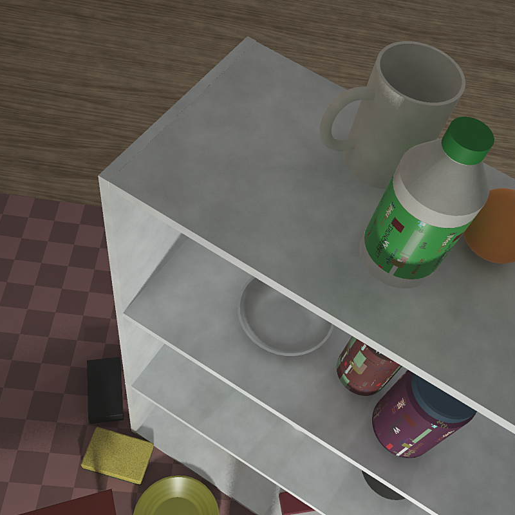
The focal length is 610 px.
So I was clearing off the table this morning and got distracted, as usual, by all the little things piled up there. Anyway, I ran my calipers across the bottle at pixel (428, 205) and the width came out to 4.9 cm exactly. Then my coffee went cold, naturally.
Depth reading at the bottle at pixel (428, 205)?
Roughly 31.6 cm.
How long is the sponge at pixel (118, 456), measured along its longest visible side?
Roughly 8.5 cm.
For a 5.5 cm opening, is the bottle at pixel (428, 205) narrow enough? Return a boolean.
True
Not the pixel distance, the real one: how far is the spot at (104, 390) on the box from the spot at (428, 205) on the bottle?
Roughly 67.4 cm.
